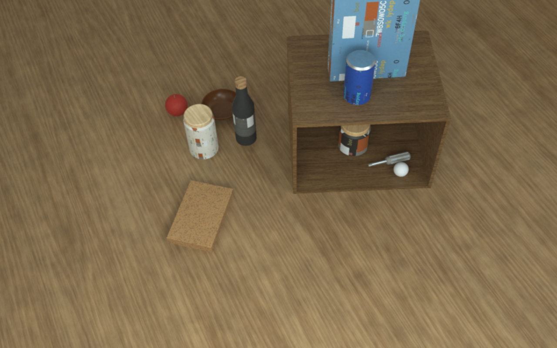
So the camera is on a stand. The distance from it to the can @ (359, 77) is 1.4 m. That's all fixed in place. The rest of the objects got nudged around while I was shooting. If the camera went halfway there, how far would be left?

0.7 m

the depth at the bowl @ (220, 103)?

About 1.85 m

